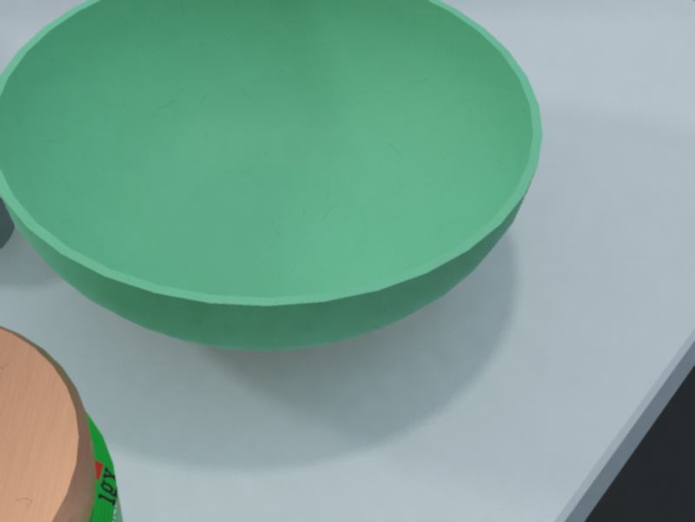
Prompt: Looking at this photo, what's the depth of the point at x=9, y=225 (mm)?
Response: 410 mm

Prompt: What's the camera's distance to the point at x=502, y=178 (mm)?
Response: 391 mm

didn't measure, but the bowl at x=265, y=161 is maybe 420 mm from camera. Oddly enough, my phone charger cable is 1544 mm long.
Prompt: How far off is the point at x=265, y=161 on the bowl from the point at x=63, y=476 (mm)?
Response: 231 mm

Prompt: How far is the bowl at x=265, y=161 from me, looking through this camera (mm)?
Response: 439 mm

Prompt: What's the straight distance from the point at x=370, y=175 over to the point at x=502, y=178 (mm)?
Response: 61 mm

